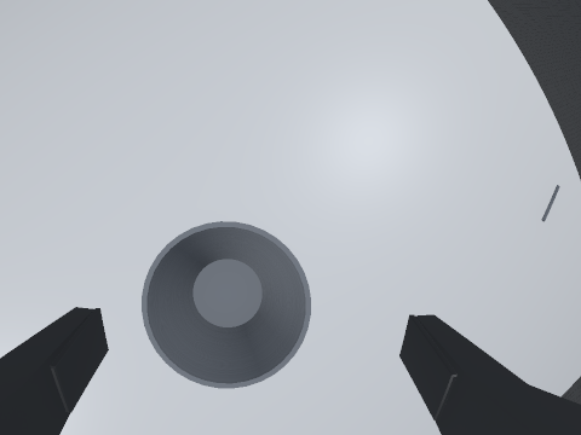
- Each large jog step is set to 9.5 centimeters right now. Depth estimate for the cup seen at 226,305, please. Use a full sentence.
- Seen from the camera, the cup seen at 226,305 lies at a depth of 29 centimeters.
